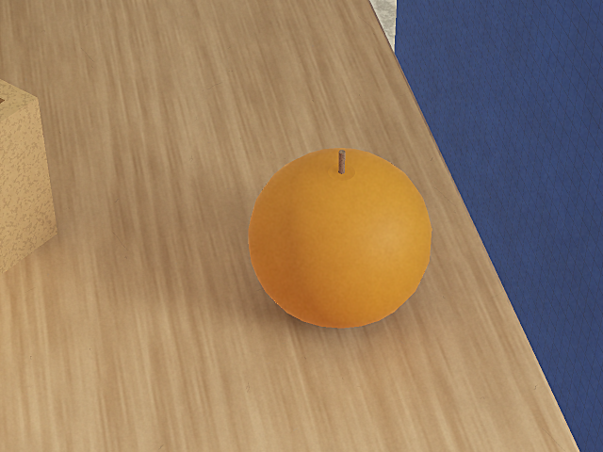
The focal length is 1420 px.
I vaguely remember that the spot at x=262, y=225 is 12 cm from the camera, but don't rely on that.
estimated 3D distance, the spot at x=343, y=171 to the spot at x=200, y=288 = 9 cm
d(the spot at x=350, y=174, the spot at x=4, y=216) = 15 cm
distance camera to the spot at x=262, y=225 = 57 cm
